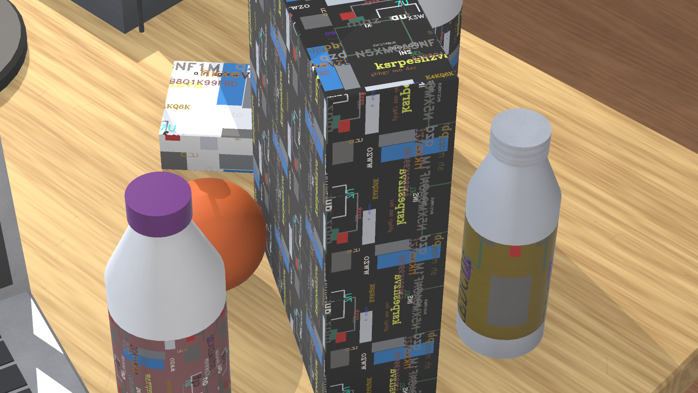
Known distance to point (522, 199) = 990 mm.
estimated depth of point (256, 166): 1118 mm
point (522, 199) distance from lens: 990 mm
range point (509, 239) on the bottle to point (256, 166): 200 mm
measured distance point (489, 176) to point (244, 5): 422 mm
